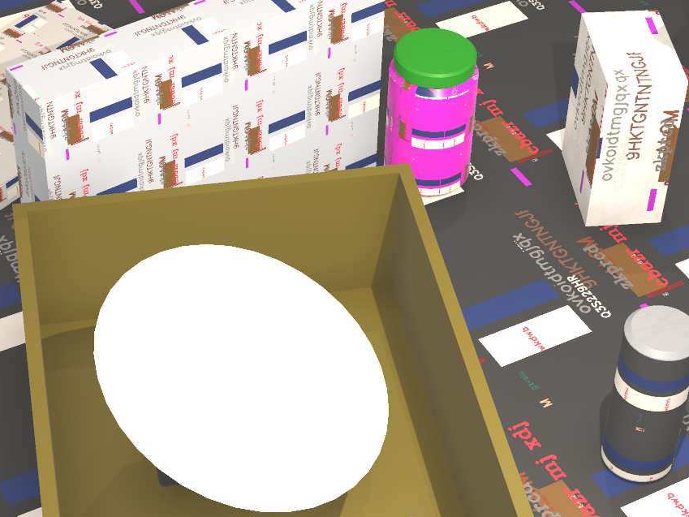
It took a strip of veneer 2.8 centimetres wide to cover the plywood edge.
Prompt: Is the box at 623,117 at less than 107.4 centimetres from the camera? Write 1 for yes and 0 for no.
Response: 0

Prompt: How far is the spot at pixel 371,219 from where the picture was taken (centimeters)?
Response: 139.5 centimetres

